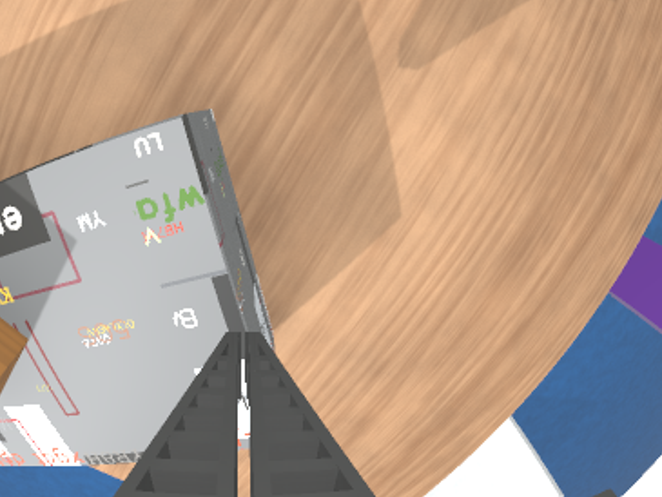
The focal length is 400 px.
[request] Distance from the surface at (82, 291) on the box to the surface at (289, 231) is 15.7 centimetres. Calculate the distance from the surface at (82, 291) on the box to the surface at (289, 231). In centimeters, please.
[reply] 15.7 centimetres
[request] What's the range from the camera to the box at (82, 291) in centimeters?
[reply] about 15 centimetres
